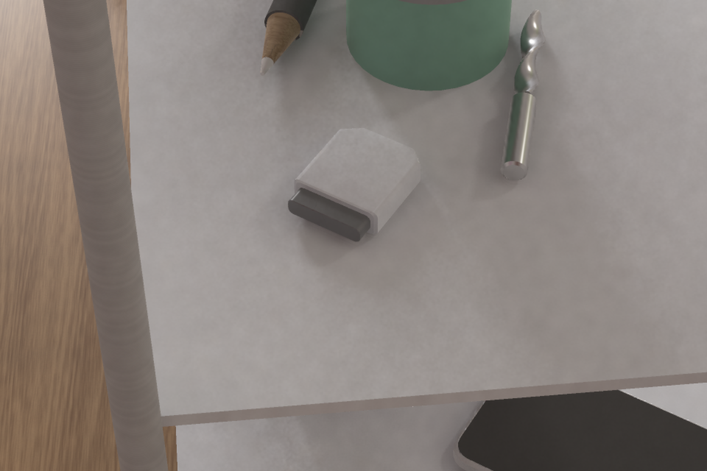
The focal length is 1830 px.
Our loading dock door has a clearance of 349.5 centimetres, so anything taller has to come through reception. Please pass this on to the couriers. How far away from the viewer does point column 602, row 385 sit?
56.8 centimetres
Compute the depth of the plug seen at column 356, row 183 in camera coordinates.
60.9 centimetres
